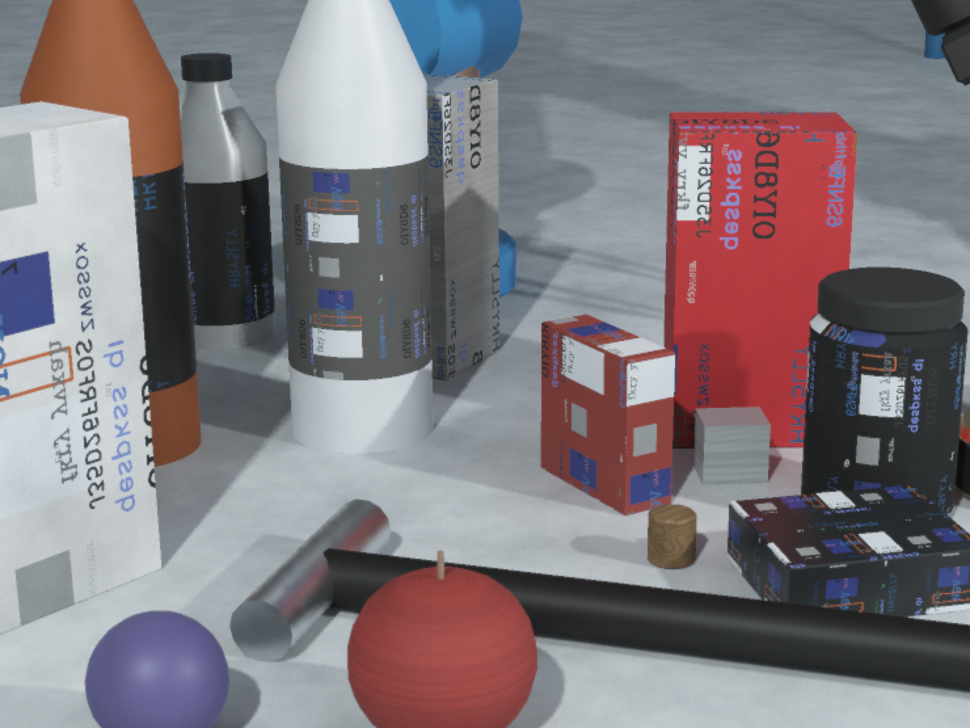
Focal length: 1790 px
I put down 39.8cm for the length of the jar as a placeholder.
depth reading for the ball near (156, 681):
61.9cm
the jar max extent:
10.5cm
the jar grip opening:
7.1cm
